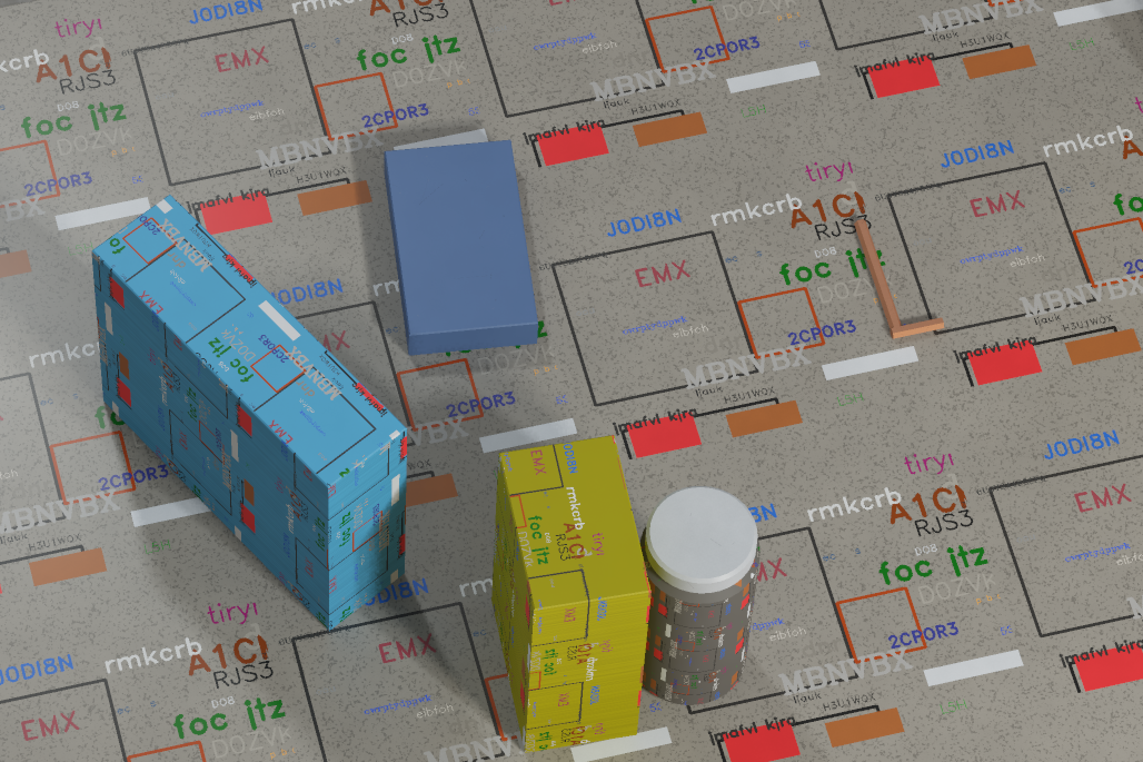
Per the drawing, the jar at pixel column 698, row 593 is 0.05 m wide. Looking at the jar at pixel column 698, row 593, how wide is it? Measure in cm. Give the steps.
Physical span ≈ 5.0 cm, as given
Answer: 5.0 cm
